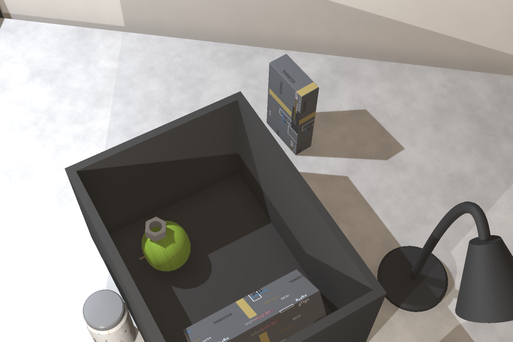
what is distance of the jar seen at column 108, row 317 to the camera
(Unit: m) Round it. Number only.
1.03
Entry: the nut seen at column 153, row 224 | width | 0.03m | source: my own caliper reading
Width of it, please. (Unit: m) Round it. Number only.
0.03
